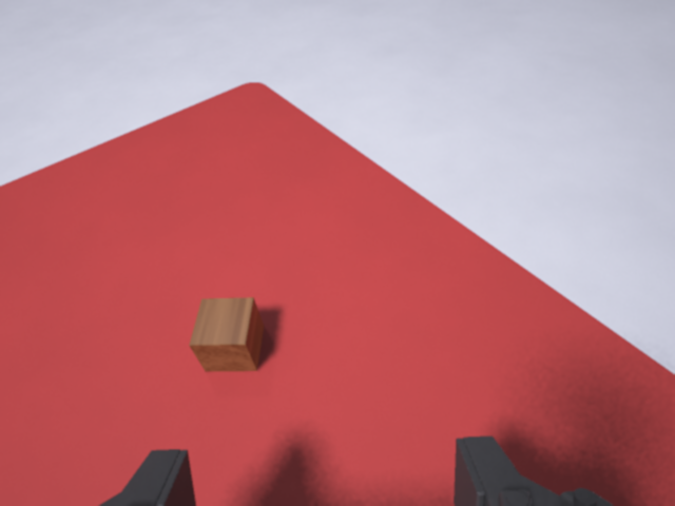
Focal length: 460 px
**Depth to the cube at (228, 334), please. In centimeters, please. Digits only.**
20.1

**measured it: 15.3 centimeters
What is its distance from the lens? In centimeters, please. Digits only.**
15.3

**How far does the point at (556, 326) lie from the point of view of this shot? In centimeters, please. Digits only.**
16.6

